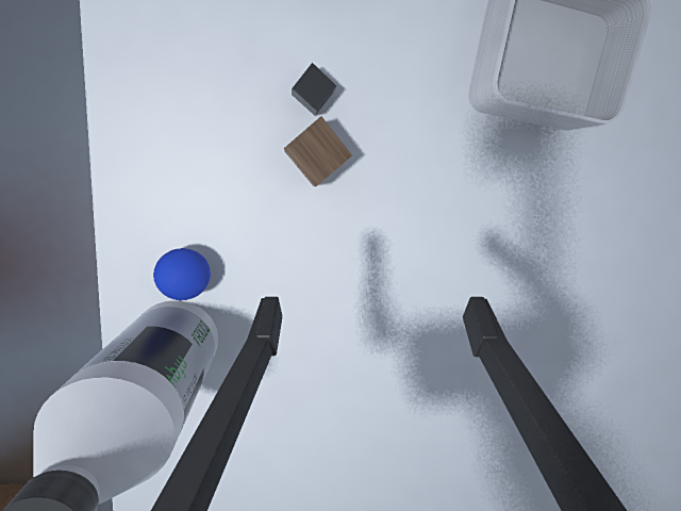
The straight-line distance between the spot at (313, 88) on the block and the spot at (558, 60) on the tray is 21 cm.
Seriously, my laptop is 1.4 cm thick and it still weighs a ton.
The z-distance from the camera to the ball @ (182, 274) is 25 cm.
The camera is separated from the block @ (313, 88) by 25 cm.
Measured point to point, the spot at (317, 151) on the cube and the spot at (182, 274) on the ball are 13 cm apart.
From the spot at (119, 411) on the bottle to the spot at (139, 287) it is 14 cm.
